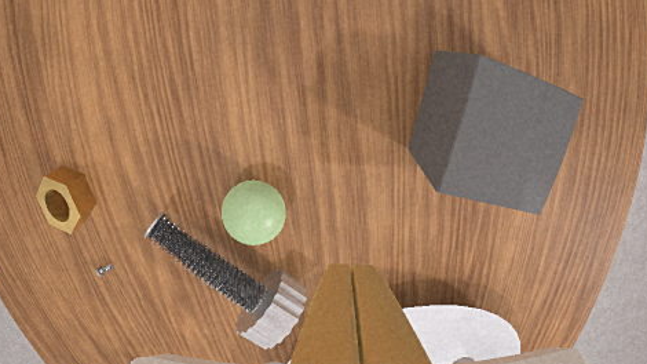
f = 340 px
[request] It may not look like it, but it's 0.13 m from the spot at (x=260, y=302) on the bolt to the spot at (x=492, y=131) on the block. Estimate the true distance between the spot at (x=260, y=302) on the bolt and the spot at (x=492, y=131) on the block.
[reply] 0.13 m
